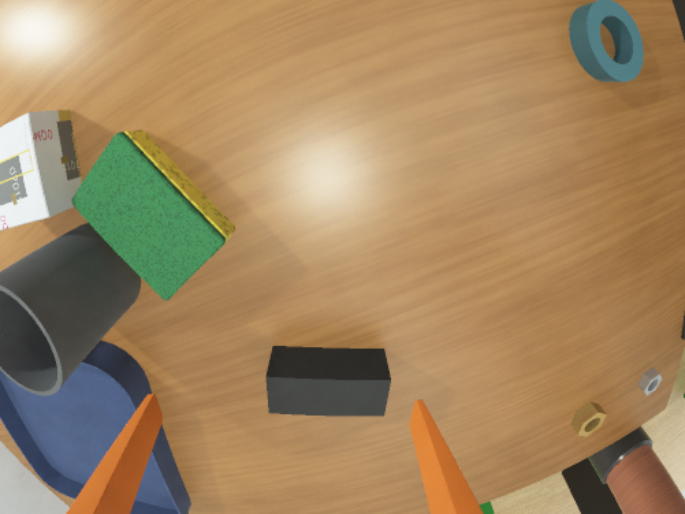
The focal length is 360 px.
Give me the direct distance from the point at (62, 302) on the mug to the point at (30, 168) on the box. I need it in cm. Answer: Roughly 8.4 centimetres.
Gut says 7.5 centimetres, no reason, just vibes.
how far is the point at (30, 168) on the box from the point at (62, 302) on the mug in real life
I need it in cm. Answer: Roughly 8.4 centimetres.
